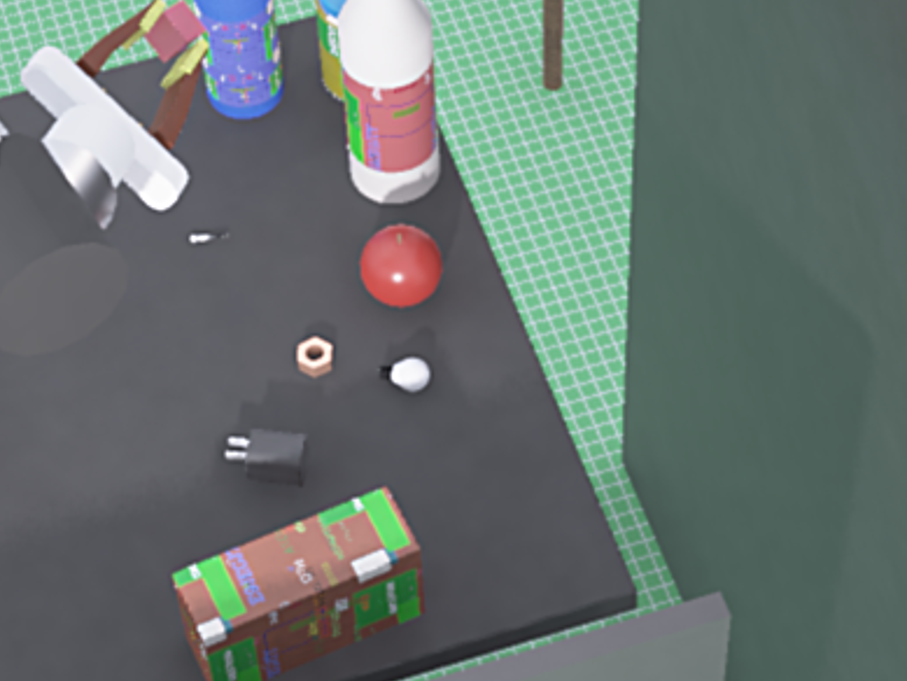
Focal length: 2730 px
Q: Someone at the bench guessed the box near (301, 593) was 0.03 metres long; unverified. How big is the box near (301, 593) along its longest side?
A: 0.18 metres
